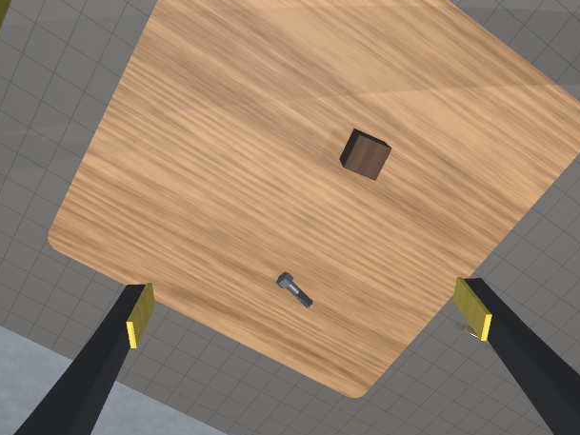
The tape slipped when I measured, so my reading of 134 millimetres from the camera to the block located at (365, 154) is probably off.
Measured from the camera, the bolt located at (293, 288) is 448 millimetres away.
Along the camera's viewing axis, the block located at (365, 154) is 376 millimetres out.
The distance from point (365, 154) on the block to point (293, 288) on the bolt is 162 millimetres.
